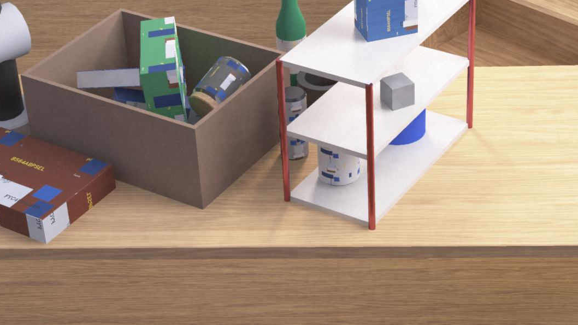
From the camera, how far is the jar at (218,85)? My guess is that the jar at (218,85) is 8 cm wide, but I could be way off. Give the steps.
True size ≈ 6.1 cm
Opposite edges: (207, 73), (227, 97)
Size in the image = √((227 - 207)² + (97 - 73)²) = 31 px
Focal length ≈ 1380 px
Depth = focal length × true size / size in the image = 1380 × 6.1 / 31 = 271.5 cm
